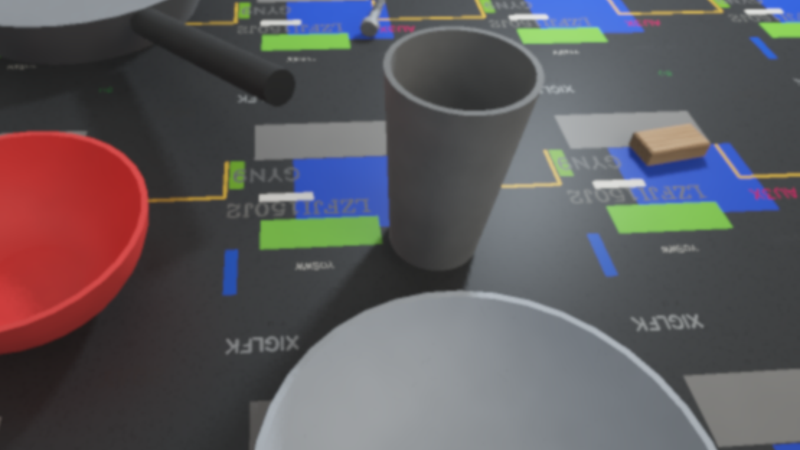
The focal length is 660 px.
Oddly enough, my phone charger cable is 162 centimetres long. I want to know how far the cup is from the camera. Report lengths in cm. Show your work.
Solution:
Real size ≈ 6.3 cm
Opposite edges: (385, 120), (506, 170)
Size in the image = √((506 − 385)² + (170 − 120)²) = 131 px
Depth = focal length × real size ÷ size in the image = 660 × 6.3 ÷ 131 = 31.7 cm
